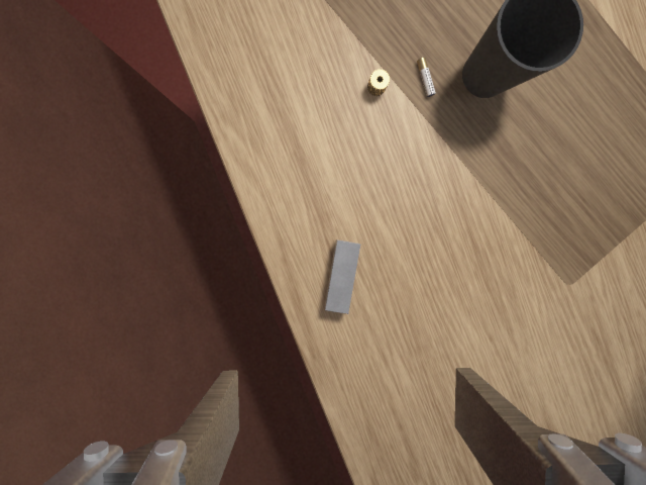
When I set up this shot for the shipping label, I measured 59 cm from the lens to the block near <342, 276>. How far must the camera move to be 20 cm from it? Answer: Going by the figure you gave, it's 39 cm.
